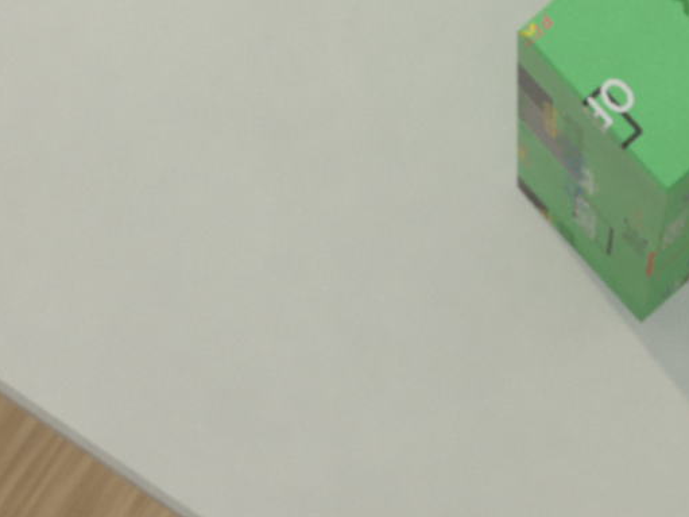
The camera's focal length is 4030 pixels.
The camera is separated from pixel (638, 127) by 74.1cm.
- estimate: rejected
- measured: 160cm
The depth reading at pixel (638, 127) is 160cm.
